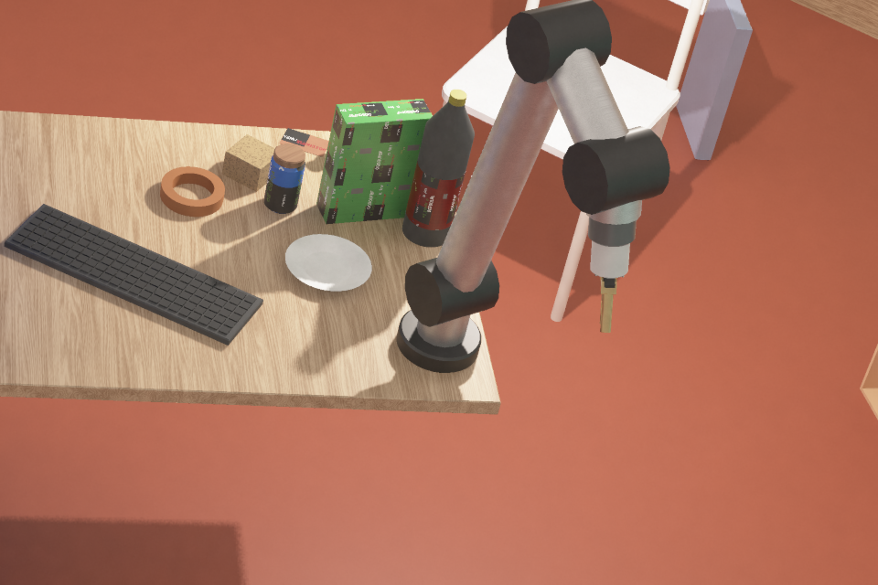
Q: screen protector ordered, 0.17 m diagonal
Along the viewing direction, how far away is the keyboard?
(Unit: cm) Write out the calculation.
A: Real size ≈ 43.2 cm
Edges: (22, 224), (246, 322)
Apparent size = √((246 − 22)² + (322 − 224)²) = 244 px
Focal length ≈ 2440 px
Depth = focal length × real size / apparent size = 2440 × 43.2 / 244 = 432.0 cm
